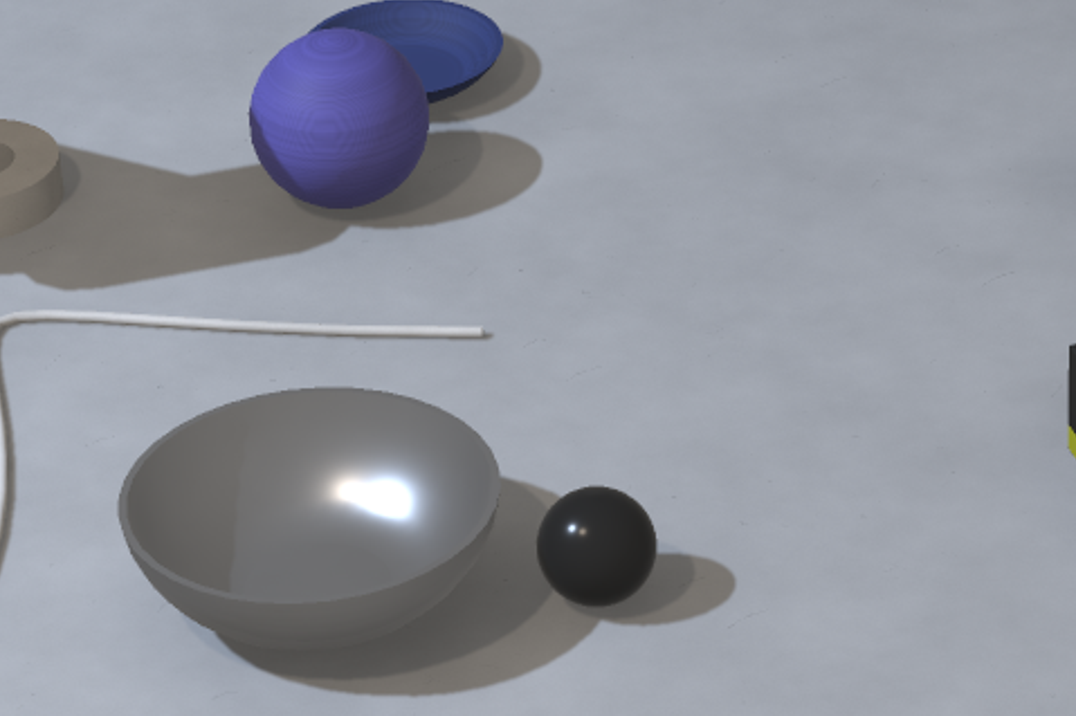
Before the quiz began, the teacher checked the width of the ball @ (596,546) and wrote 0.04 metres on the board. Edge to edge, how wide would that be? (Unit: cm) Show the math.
Real size = 4.0 cm, as given
No estimate is needed, so the answer is 4.0 cm.
